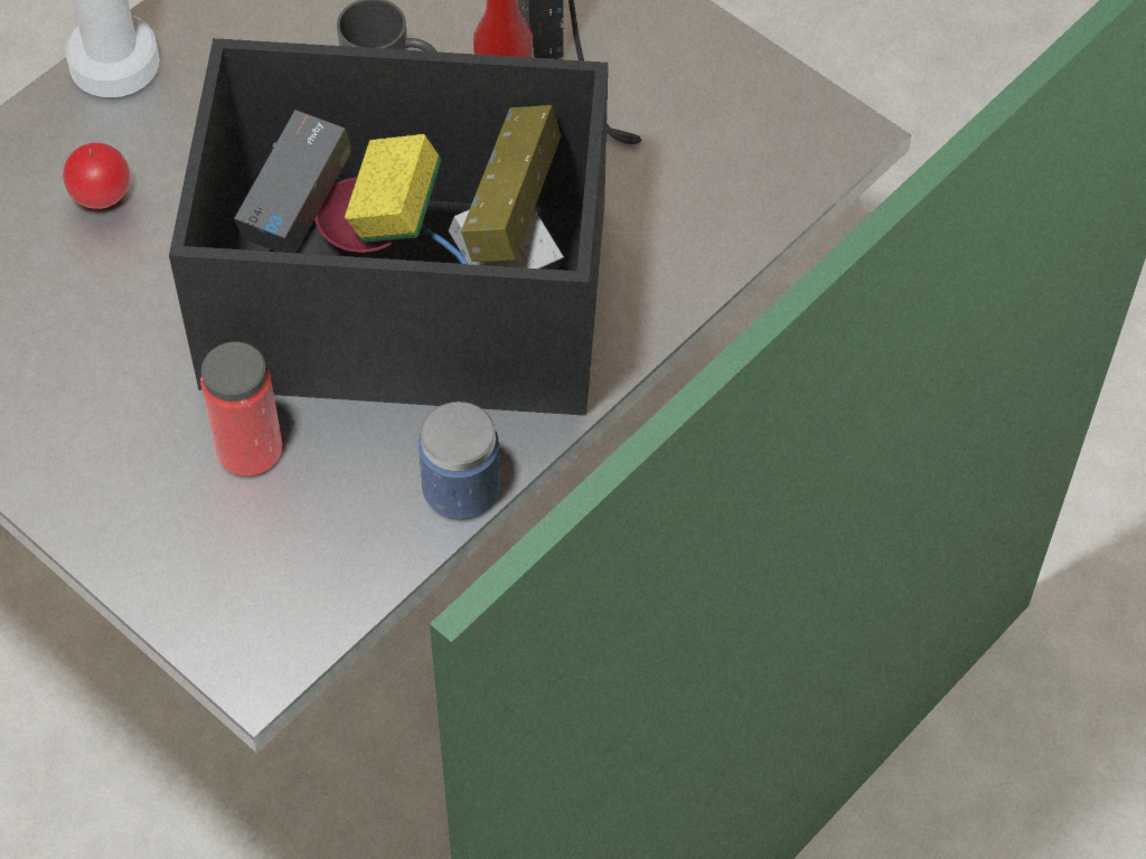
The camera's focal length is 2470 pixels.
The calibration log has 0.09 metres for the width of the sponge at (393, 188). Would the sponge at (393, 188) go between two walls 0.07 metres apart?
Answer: no
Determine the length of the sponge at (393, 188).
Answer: 0.13 metres
